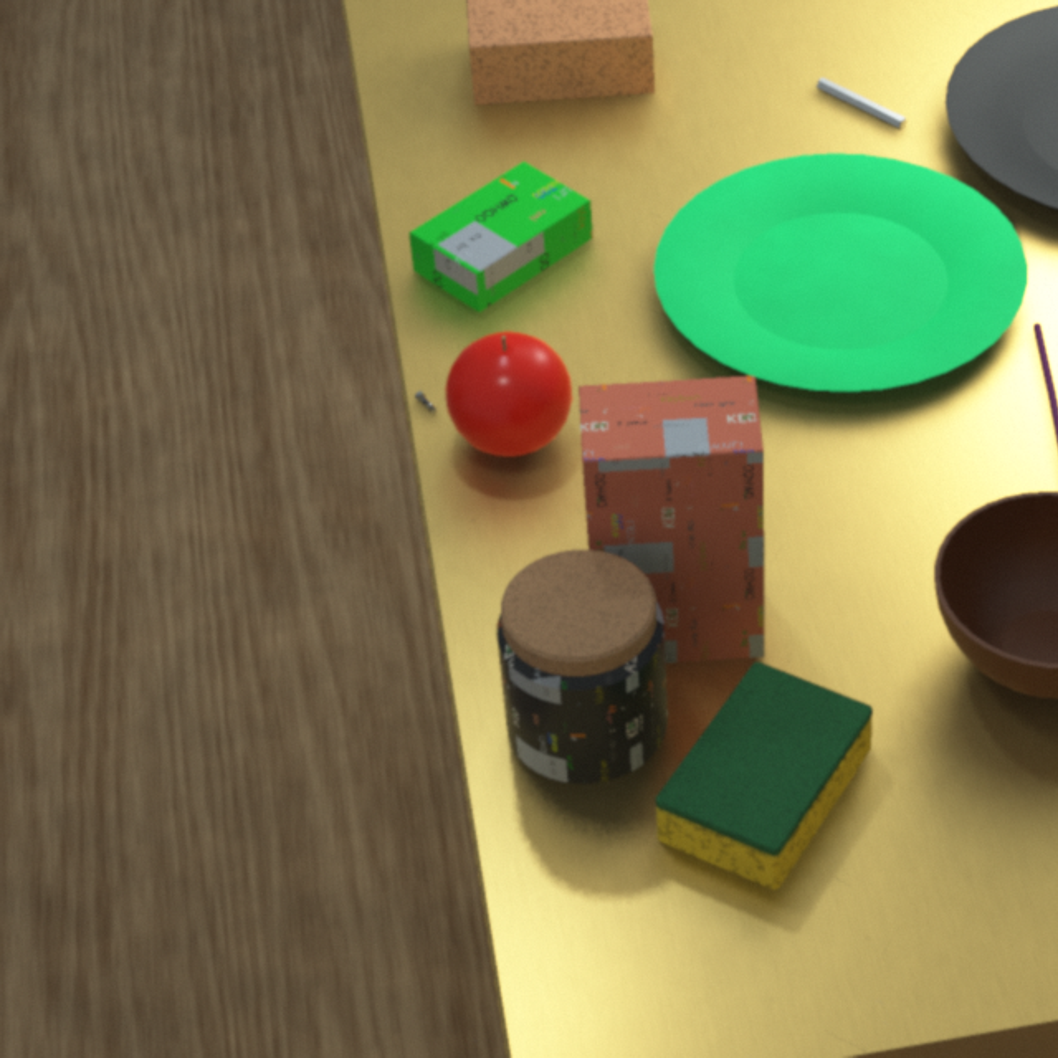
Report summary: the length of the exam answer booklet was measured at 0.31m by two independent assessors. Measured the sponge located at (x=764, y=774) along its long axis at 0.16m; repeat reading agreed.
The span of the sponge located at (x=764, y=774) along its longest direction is 0.16m.
